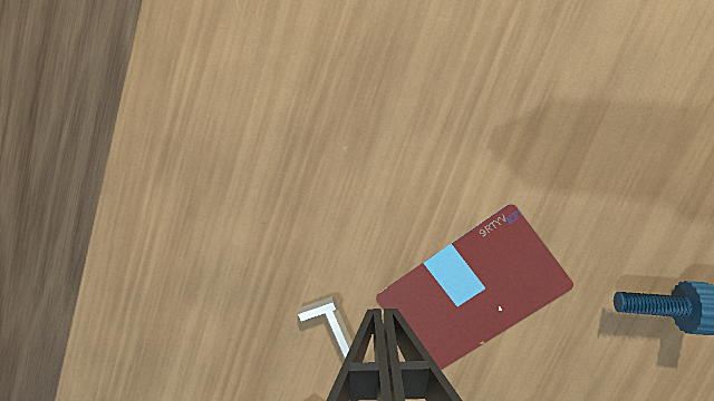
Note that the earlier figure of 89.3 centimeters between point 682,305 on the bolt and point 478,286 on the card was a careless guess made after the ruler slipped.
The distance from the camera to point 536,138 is 21 centimeters.
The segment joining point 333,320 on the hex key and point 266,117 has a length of 11.1 centimeters.
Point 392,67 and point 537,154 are 8.1 centimeters apart.
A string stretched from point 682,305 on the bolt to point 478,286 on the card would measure 9 centimeters.
